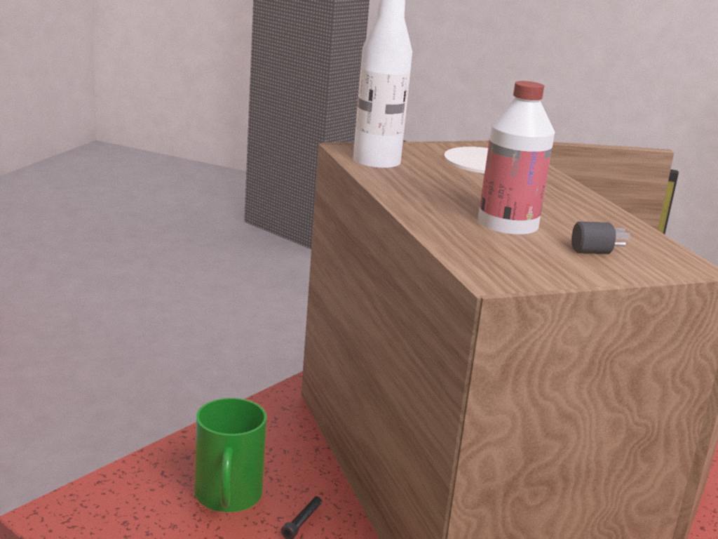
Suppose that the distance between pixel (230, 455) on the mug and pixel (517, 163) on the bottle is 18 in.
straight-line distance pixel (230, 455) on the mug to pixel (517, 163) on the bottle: 18 in.
